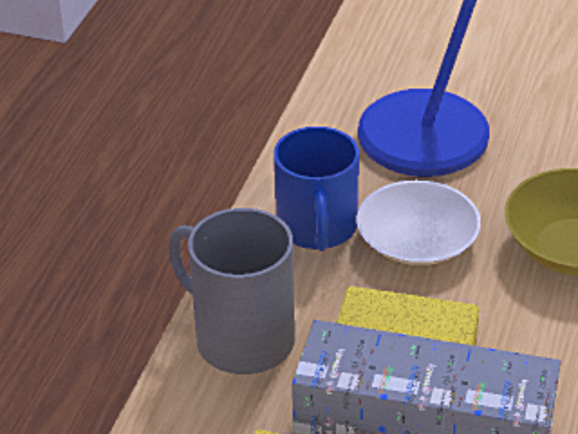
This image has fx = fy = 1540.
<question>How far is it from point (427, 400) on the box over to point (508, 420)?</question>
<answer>6 cm</answer>
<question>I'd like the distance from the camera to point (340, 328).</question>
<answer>120 cm</answer>
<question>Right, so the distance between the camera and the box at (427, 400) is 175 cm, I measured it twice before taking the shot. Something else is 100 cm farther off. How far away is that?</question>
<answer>275 cm</answer>
